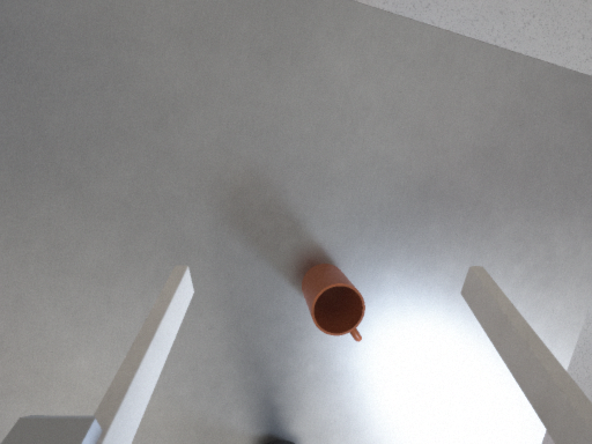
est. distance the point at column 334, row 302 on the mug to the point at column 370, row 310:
6 centimeters.
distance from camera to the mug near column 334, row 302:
46 centimeters.
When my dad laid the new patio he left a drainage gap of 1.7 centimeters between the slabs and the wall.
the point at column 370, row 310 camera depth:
48 centimeters.
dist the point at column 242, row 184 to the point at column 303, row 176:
8 centimeters.
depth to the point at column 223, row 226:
43 centimeters.
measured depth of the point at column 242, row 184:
43 centimeters.
